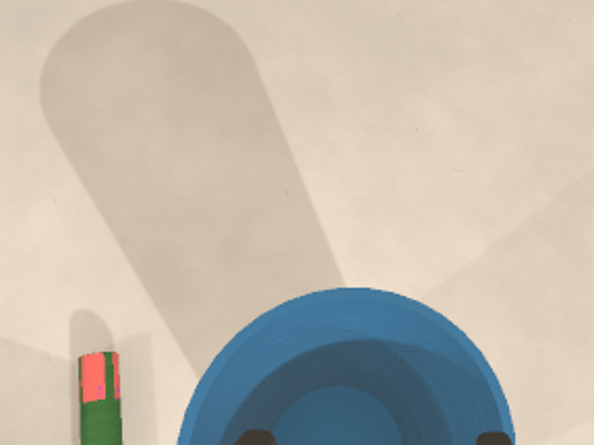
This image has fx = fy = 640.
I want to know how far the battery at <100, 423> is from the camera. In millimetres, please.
260 mm

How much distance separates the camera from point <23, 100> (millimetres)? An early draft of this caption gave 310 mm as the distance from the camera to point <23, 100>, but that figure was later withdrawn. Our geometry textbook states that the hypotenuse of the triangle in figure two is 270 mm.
323 mm

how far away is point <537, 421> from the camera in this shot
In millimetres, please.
267 mm

